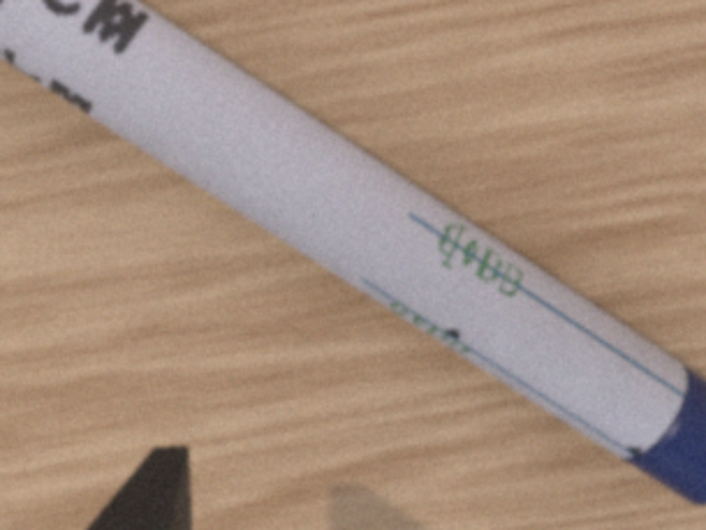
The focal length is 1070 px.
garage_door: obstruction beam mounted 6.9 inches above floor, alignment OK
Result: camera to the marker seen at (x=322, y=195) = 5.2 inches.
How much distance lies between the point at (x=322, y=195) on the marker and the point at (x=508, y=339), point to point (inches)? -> 1.2
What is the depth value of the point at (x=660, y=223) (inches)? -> 5.9
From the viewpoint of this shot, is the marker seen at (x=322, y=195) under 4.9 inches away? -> nope
